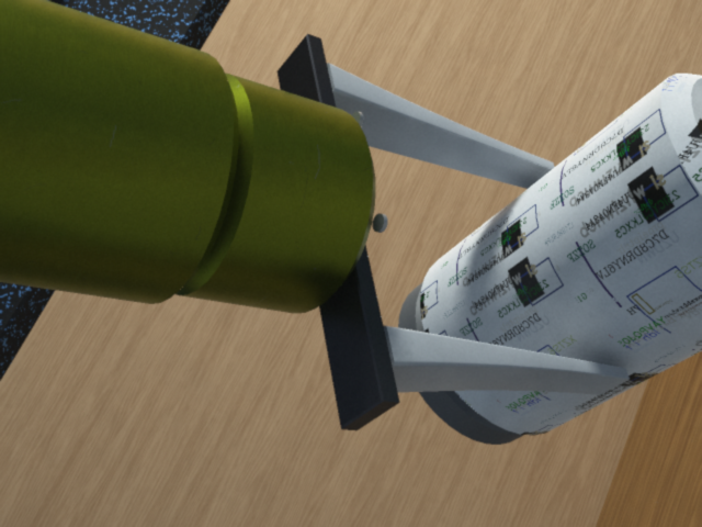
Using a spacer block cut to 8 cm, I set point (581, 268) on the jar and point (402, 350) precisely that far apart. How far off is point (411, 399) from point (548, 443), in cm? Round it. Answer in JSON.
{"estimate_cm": 21}

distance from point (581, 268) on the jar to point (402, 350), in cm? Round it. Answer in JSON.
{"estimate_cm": 8}

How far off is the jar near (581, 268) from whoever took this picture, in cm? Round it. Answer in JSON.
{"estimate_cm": 28}

